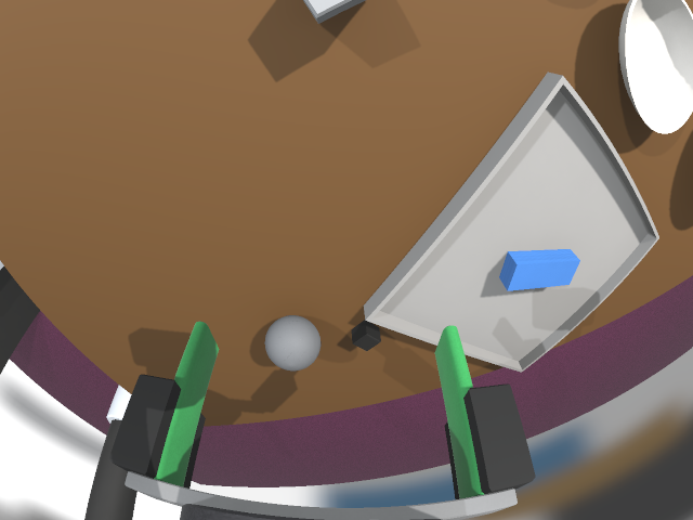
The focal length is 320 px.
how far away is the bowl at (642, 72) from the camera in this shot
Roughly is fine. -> The bowl at (642, 72) sits about 0.12 metres away.
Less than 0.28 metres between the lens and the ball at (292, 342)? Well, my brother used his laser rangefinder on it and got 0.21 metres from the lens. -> yes
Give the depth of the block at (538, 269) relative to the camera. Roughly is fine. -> 0.2 metres from the camera.
